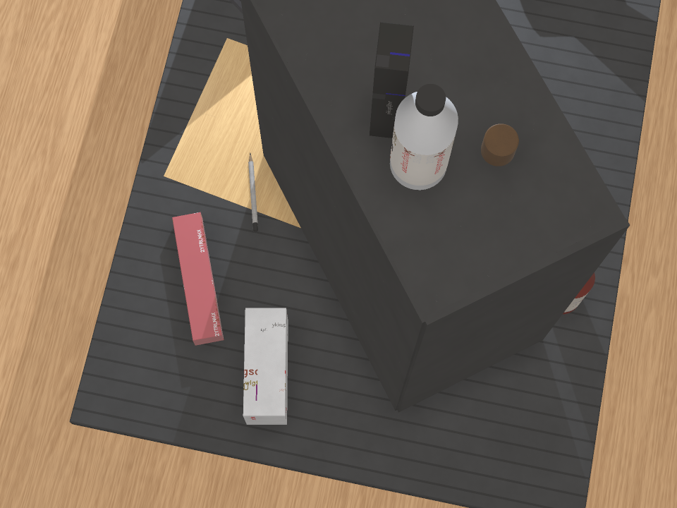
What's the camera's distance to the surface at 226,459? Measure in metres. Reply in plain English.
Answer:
The surface at 226,459 has a depth from the camera of 2.69 meters.
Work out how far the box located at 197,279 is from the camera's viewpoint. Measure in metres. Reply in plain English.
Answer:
The depth of the box located at 197,279 is 1.97 meters.
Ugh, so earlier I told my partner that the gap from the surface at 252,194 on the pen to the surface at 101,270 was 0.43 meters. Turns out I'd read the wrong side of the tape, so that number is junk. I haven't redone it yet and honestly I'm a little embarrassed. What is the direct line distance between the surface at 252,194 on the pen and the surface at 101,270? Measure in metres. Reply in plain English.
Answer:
Straight-line distance, the surface at 252,194 on the pen to the surface at 101,270: 0.87 meters.
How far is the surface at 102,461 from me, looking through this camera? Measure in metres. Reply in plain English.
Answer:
The z-distance from the camera to the surface at 102,461 is 2.69 meters.
